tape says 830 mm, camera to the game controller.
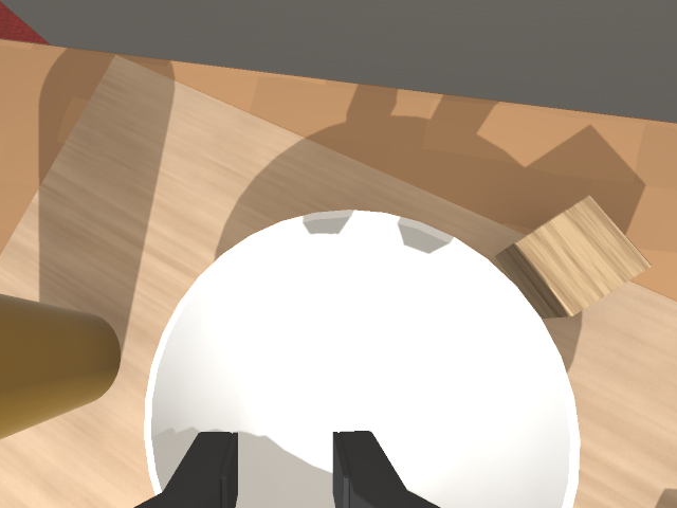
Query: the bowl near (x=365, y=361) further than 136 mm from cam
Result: yes
